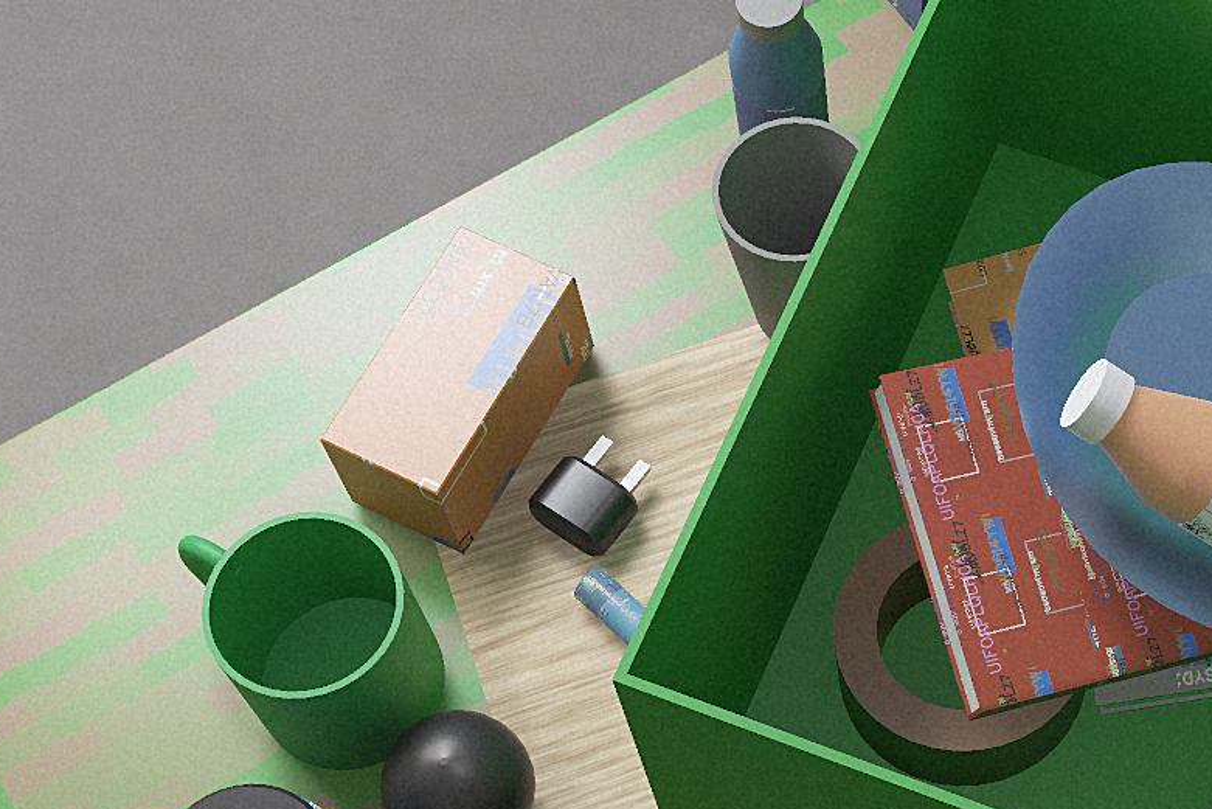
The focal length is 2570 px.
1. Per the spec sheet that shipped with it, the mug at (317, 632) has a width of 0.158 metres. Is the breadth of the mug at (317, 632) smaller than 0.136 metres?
No.
